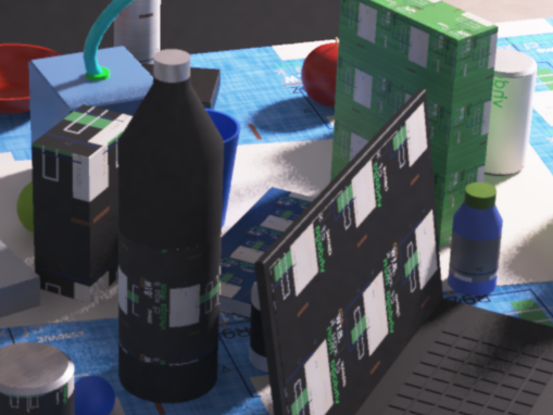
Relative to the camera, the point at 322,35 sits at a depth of 3.34 metres.
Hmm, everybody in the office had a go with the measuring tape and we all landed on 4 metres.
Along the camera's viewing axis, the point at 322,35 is 4 metres out.
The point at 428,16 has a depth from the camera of 2.26 metres.
